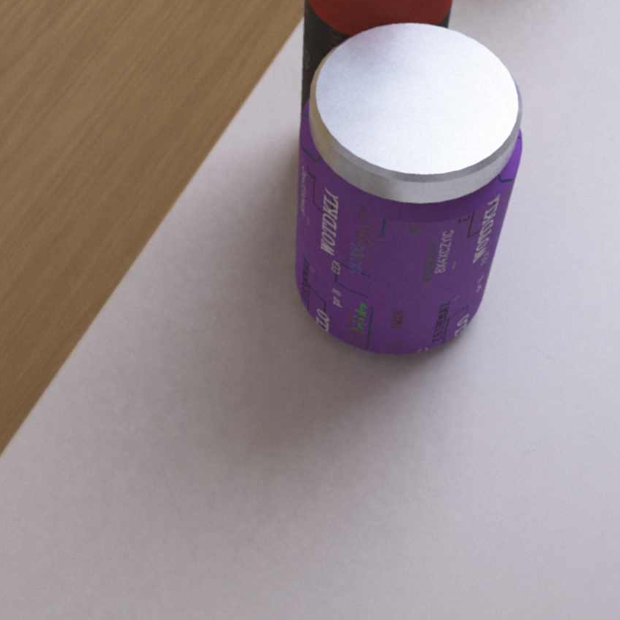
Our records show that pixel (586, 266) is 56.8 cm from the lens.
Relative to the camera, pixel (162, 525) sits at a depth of 49.1 cm.
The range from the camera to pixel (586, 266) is 56.8 cm.
